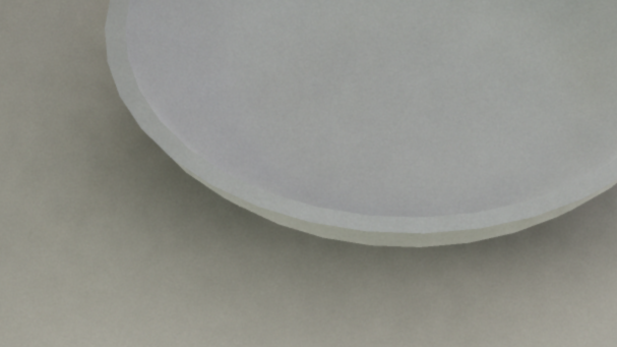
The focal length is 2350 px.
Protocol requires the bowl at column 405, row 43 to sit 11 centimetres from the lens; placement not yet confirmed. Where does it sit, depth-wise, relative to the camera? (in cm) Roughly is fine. 37 centimetres
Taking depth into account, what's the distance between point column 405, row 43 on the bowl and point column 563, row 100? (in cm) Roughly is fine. 3 centimetres
